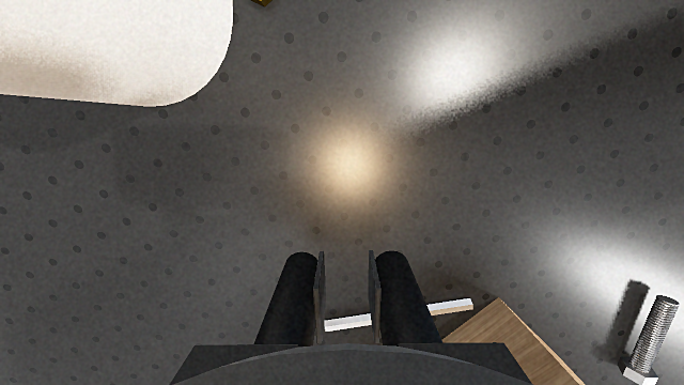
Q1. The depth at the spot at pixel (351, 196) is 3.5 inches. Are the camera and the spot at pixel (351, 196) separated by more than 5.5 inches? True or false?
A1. false

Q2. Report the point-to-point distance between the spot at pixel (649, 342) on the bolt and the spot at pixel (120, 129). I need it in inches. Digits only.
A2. 8.7

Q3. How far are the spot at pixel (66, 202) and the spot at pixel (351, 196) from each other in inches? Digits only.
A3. 4

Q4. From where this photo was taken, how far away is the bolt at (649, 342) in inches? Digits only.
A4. 4

